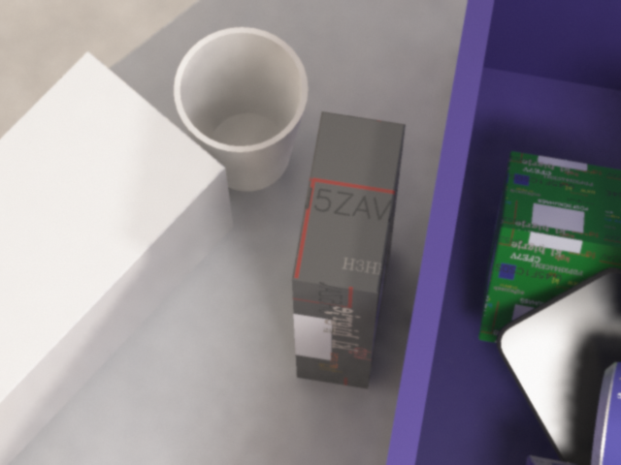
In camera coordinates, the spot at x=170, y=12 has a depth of 1.941m.
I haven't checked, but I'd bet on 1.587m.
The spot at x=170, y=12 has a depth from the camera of 1.941m.
